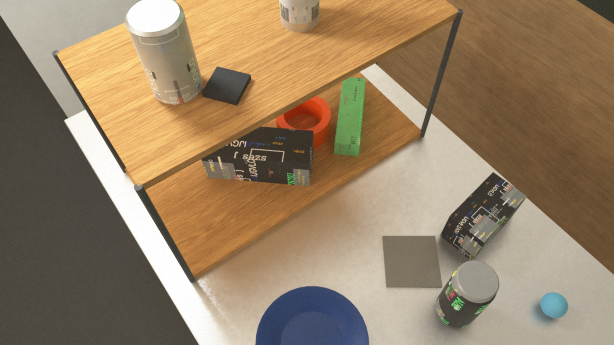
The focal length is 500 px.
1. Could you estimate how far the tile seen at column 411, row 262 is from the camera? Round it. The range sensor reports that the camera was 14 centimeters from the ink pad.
Approximately 85 centimeters.
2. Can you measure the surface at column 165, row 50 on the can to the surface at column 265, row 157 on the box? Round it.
Approximately 34 centimeters.
